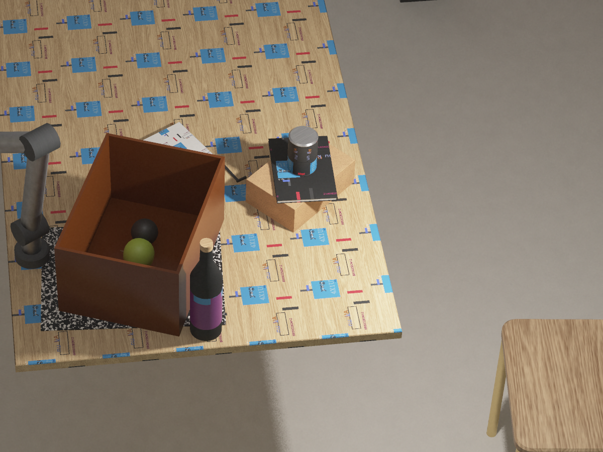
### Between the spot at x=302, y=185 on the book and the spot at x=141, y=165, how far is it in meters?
0.4

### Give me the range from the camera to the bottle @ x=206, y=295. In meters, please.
4.86

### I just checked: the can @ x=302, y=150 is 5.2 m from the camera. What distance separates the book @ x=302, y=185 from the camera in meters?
5.25

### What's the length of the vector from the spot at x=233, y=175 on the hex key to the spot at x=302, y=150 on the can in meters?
0.26

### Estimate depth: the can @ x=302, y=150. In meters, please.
5.2

